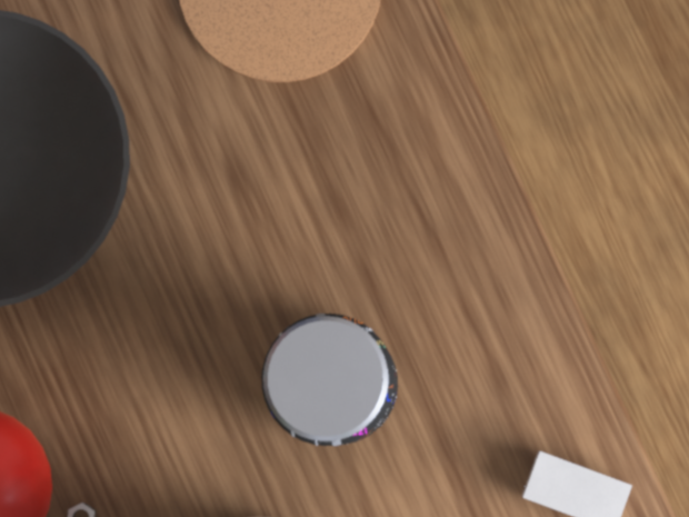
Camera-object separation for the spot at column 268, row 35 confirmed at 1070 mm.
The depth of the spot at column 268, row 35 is 1070 mm.
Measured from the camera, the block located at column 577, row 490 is 1031 mm away.
